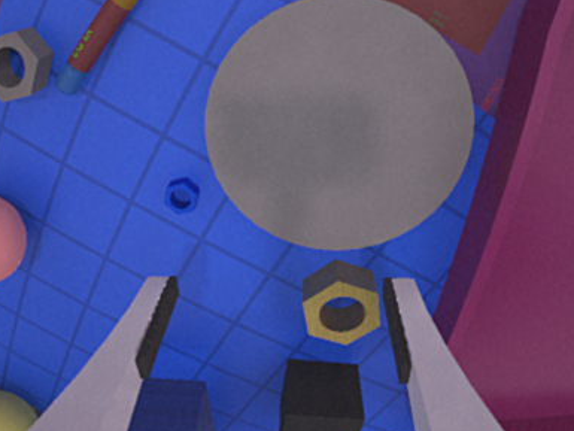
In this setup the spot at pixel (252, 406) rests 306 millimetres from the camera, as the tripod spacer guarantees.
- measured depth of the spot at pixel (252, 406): 306 millimetres
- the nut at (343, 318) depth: 254 millimetres
